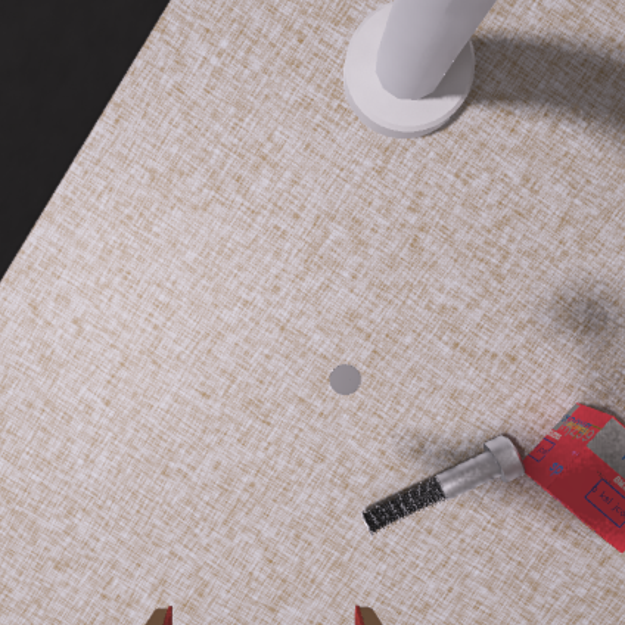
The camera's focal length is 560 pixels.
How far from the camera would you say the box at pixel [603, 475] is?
38 centimeters
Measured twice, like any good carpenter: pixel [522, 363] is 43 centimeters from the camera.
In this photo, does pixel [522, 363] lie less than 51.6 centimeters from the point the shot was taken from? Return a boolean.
True
